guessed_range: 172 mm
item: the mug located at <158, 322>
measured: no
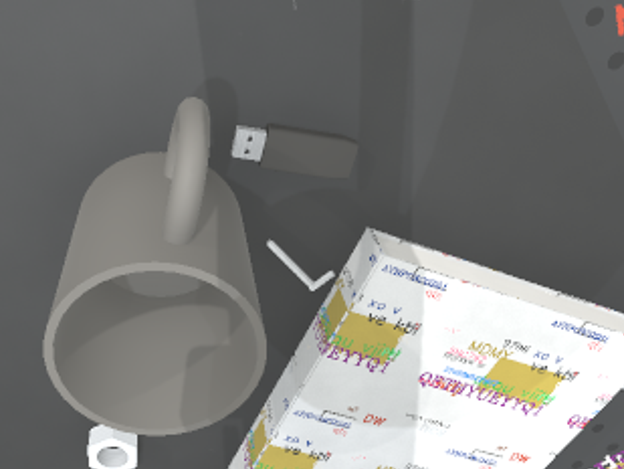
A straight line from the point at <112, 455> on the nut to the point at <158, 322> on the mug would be 111 mm long.
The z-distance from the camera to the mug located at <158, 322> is 265 mm.
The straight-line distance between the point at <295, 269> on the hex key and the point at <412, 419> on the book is 101 mm.
